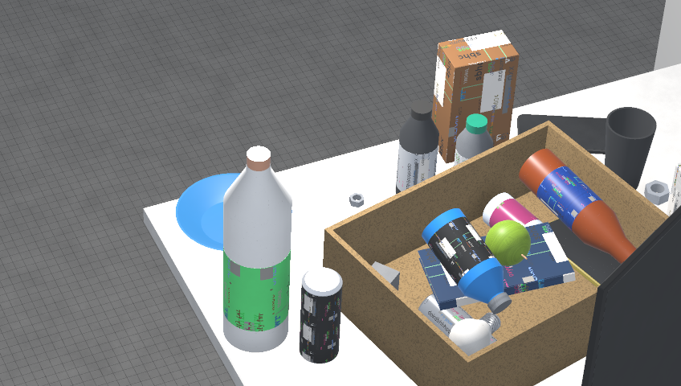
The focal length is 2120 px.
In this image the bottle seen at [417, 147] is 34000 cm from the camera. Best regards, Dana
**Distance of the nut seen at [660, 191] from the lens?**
309 cm

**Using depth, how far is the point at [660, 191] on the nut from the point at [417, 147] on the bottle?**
38 cm

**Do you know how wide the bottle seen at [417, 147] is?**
5 cm

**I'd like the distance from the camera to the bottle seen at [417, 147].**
I think there's been a mix-up: it looks like 298 cm, not 34000 cm.

